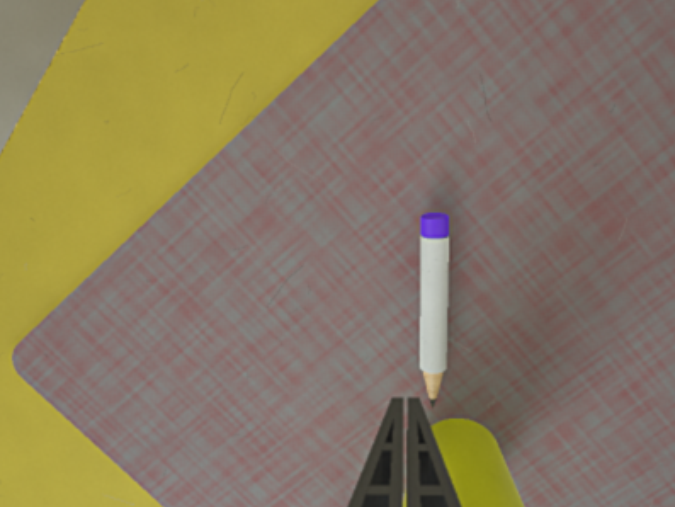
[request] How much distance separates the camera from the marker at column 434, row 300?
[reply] 27.8 centimeters
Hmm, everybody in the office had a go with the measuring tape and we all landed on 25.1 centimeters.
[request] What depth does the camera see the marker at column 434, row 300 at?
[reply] 25.1 centimeters
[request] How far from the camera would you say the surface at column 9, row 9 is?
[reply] 55.1 centimeters
